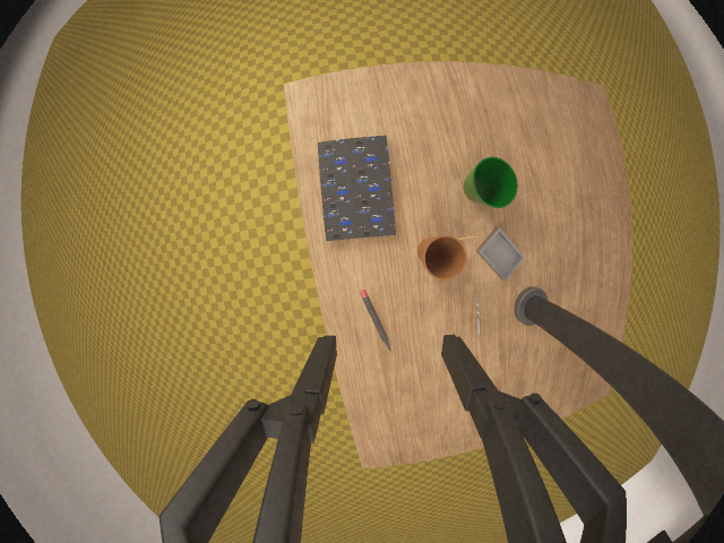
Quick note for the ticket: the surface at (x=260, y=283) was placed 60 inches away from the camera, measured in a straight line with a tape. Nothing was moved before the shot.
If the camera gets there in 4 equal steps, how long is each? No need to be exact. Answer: That comes to 15 inches.
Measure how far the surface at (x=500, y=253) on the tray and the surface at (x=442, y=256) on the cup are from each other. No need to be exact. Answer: Straight line: 7 inches.
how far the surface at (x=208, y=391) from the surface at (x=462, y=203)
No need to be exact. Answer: 85 inches
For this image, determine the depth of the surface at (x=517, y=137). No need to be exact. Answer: The camera is 22 inches from the surface at (x=517, y=137).
